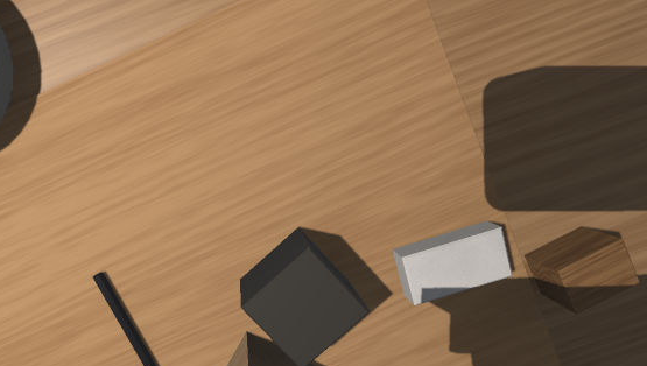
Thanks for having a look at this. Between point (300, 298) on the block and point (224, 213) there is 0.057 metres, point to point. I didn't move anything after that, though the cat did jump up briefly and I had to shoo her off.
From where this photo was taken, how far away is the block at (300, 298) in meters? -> ~0.197 metres
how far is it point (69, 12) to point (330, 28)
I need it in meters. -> ~0.117 metres
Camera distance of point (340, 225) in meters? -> ~0.235 metres
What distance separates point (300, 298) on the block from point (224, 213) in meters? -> 0.057 metres
